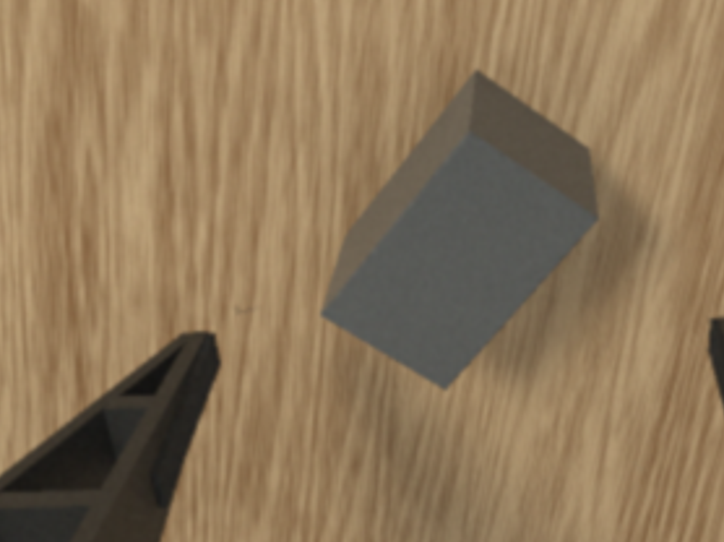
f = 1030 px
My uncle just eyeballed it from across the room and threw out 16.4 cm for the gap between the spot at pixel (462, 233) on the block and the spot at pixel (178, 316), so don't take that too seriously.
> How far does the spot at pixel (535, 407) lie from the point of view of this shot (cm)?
The camera is 22.8 cm from the spot at pixel (535, 407).
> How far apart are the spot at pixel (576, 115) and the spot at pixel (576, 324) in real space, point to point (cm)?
Looks like 4.7 cm.
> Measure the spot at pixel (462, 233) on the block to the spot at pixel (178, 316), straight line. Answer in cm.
It's about 7.7 cm.
